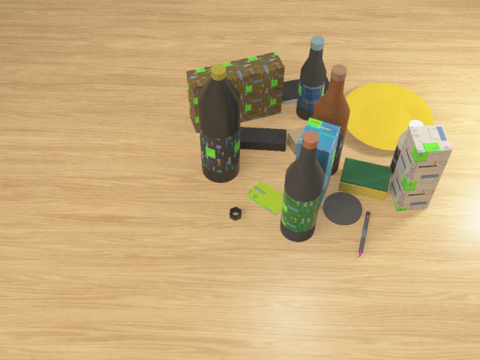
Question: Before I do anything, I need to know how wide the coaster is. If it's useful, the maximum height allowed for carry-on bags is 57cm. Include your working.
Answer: Depth ≈ 140.7 cm
Opposite edges: (323, 208), (361, 208)
Size in pixels = 361 - 323 = 38 px
Focal length ≈ 630 px
True size = depth · size in pixels / focal length = 140.7 · 38 / 630 = 8.5 cm
